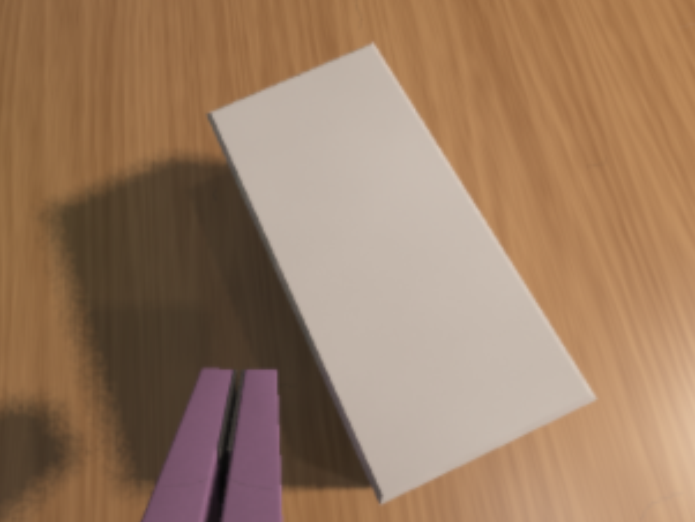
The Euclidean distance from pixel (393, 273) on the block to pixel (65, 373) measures 12 centimetres.
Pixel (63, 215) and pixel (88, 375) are 6 centimetres apart.
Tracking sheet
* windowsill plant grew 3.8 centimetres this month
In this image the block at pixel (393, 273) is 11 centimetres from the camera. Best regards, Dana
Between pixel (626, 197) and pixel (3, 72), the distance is 22 centimetres.
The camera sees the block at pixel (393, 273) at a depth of 11 centimetres.
